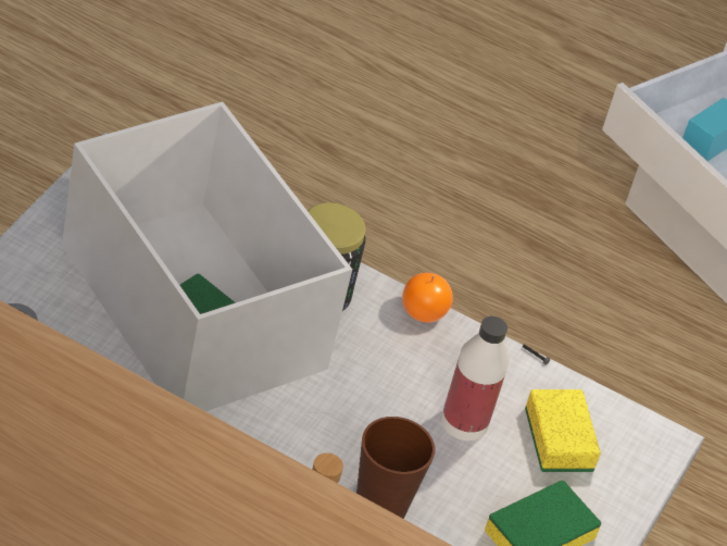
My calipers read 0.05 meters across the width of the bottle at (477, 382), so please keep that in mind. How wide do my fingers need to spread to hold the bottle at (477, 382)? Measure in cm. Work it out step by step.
Physical size ≈ 5.0 cm (given)
So the width is 5.0 cm.
